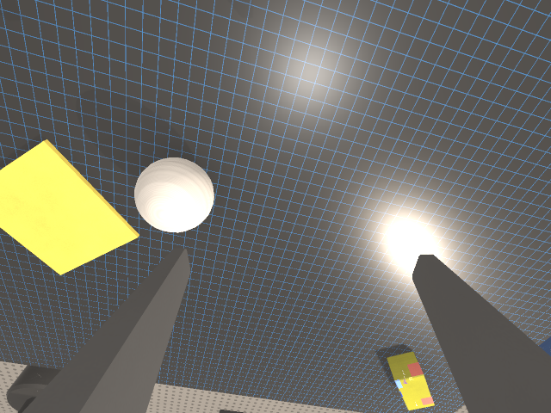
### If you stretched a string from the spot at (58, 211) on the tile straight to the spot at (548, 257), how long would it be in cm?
approximately 39.3 centimeters

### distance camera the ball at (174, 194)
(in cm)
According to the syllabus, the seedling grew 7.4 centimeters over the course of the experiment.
approximately 15.4 centimeters

